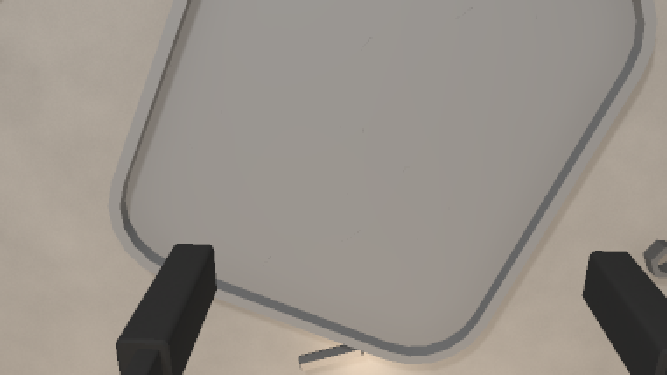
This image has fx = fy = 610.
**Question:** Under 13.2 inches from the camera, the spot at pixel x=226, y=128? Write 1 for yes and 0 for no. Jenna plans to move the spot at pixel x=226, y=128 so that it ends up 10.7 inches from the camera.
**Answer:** 1

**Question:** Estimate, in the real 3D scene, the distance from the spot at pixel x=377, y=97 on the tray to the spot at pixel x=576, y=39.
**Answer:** 3.4 inches

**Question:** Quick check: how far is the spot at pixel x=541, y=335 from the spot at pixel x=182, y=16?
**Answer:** 9.1 inches

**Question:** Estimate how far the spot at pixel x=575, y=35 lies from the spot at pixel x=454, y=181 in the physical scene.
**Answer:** 3.2 inches

